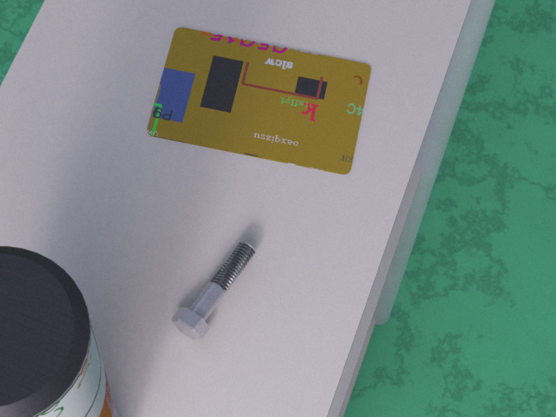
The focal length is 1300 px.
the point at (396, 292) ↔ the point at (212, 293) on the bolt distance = 59.7 cm
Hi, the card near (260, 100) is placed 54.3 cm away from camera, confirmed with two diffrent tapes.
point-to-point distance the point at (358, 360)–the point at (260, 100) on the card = 60.7 cm
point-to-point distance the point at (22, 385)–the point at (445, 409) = 80.2 cm
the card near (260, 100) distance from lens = 54.3 cm
